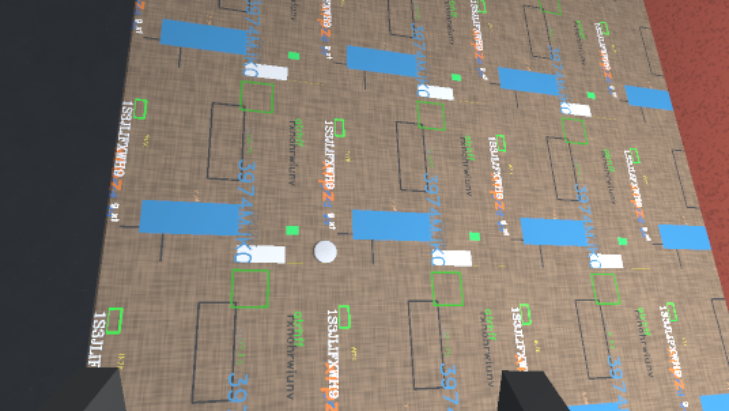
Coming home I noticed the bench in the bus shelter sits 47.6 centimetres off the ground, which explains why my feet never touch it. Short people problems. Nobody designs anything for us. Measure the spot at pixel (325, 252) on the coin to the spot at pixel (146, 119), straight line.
roughly 17.4 centimetres
